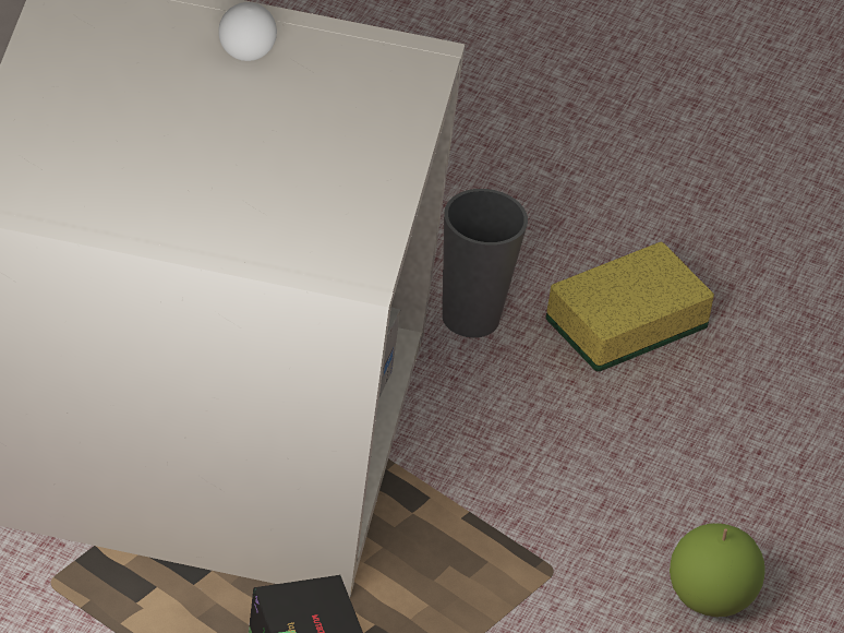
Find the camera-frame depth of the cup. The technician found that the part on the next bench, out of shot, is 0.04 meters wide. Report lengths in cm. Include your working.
True span ≈ 5.6 cm
Edge pixels: (443, 262), (515, 264)
Apparent span = √((515 − 443)² + (264 − 262)²) = 72 px
Focal length ≈ 4710 px
Depth = focal length × true span ÷ apparent span = 4710 × 5.6 ÷ 72 = 366.3 cm
